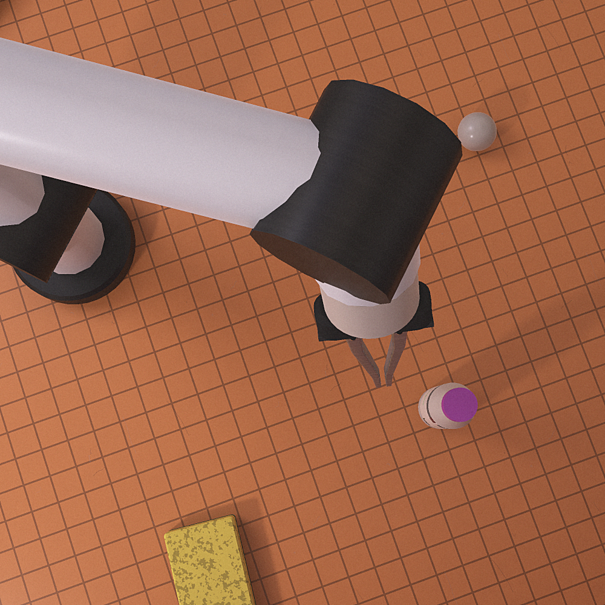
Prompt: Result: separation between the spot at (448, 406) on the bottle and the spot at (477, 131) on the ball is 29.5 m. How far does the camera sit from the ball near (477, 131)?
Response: 93.9 centimetres

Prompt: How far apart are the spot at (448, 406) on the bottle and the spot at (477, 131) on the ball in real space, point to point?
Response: 29.5 m can't be right. It looks like about 29.5 centimetres.

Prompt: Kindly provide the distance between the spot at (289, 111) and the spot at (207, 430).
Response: 34.4 centimetres

